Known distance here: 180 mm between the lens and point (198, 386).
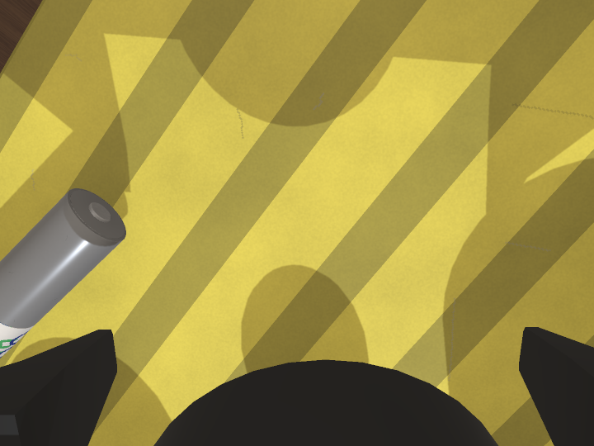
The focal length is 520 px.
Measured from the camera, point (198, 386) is 180 mm away.
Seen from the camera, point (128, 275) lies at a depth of 174 mm.
